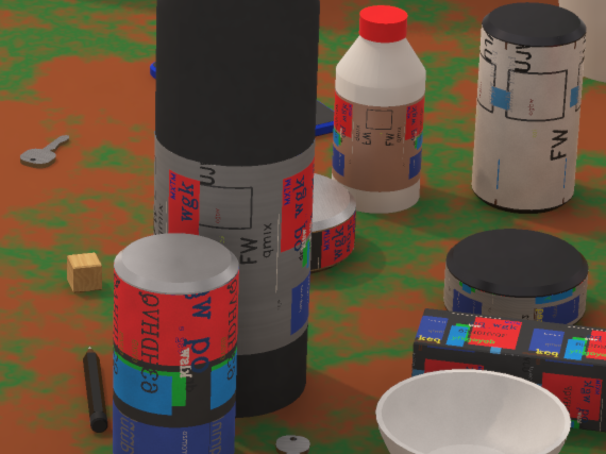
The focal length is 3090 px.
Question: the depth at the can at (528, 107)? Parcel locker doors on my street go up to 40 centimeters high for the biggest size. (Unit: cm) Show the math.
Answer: Physical span ≈ 6.5 cm
Edge pixels: (476, 104), (579, 112)
Apparent span = √((579 - 476)² + (112 - 104)²) = 103 px
Depth = focal length · physical span / apparent span = 3090 · 6.5 / 103 = 195.0 cm
